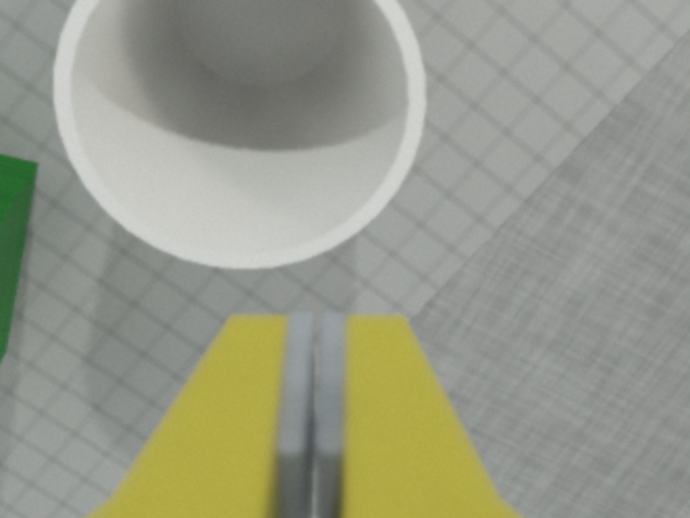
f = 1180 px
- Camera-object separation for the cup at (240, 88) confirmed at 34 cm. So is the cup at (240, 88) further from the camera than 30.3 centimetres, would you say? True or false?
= True
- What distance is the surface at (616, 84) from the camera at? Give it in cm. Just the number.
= 35
